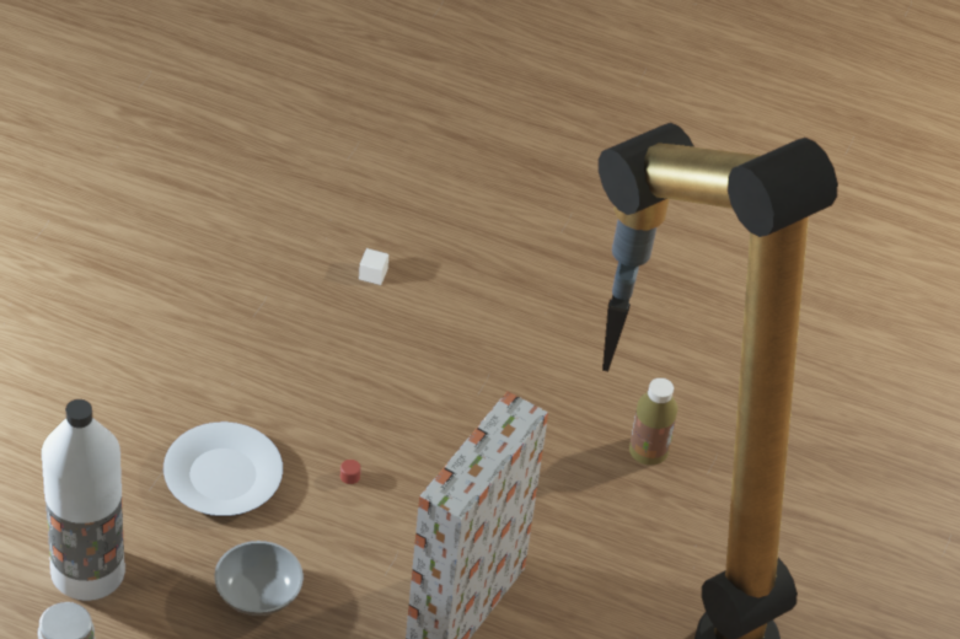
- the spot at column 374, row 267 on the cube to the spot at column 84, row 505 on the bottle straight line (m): 0.65
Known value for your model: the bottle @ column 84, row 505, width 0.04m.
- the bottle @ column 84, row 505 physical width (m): 0.04
